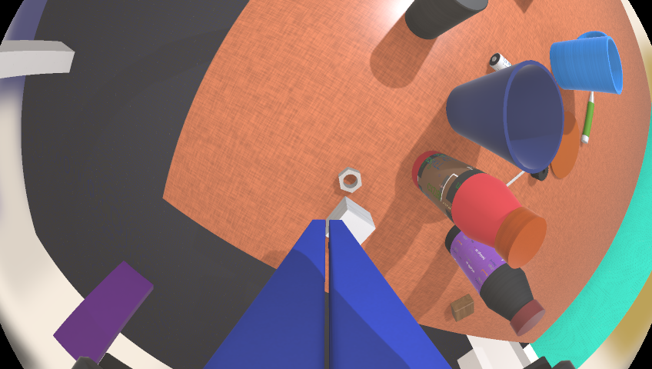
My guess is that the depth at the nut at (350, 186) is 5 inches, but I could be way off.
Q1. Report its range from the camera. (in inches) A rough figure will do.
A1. about 8 inches

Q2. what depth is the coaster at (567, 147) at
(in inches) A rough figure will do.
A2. about 7 inches

